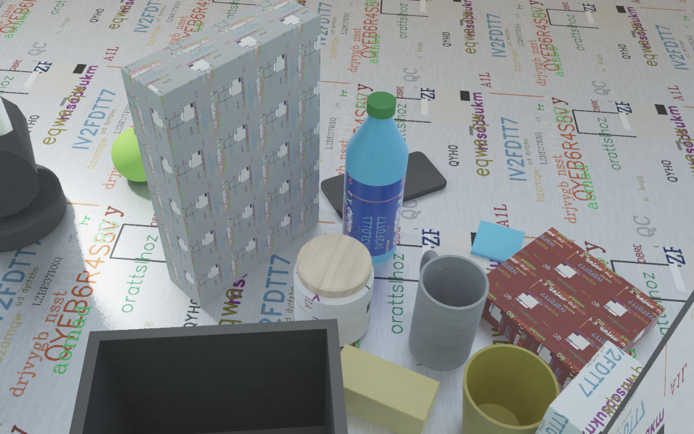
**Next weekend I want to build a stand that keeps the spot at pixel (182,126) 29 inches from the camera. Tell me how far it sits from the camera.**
The depth at the spot at pixel (182,126) is 24 inches.

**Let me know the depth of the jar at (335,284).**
The range from the camera to the jar at (335,284) is 27 inches.

